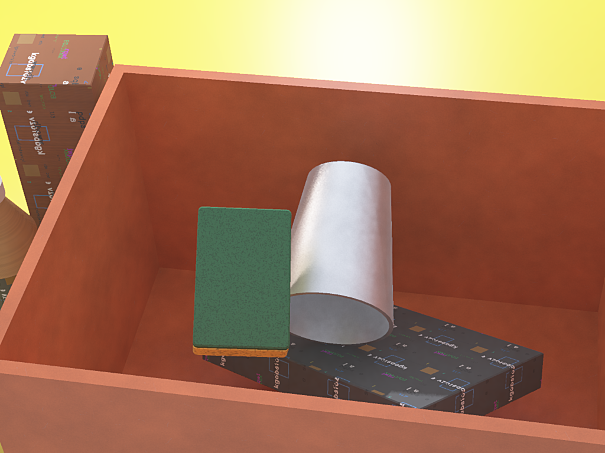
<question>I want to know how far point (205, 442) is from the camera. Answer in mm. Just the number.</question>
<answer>724</answer>
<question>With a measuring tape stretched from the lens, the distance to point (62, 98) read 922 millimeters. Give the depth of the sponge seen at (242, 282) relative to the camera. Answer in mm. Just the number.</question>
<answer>785</answer>
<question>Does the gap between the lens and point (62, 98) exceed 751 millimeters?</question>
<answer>Yes.</answer>
